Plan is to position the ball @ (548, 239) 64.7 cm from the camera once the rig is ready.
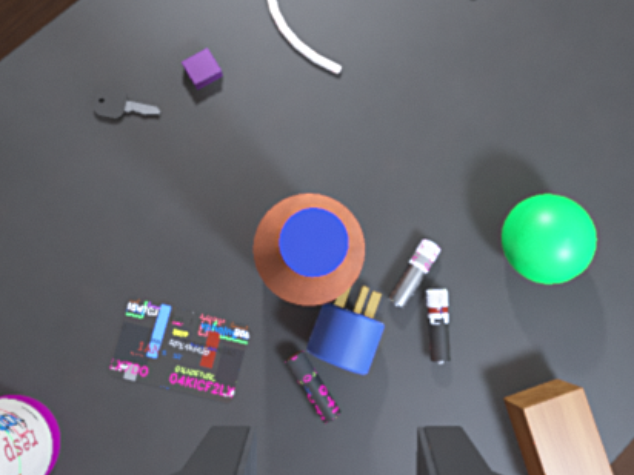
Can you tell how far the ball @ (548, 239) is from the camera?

37.8 cm

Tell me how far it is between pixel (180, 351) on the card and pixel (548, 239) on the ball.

26 cm

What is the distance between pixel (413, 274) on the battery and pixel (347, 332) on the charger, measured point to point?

7 cm

